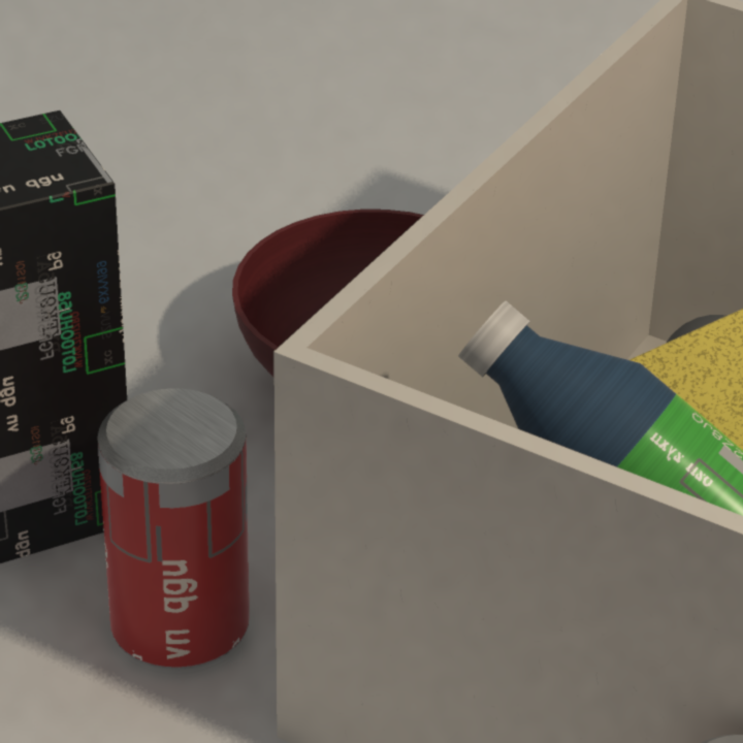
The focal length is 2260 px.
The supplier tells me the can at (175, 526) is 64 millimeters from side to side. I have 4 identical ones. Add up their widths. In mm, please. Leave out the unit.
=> 256
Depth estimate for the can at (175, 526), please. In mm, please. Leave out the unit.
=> 1003
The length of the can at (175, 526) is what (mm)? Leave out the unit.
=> 132
